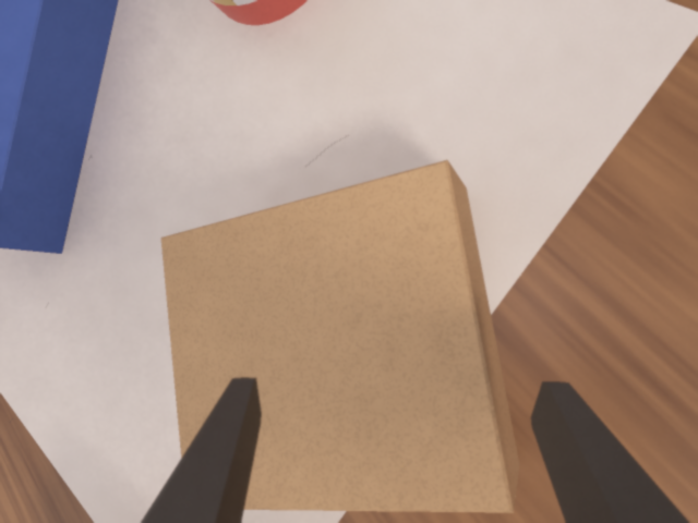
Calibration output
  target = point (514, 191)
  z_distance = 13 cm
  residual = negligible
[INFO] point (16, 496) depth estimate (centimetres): 20.1
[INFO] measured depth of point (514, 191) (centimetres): 13
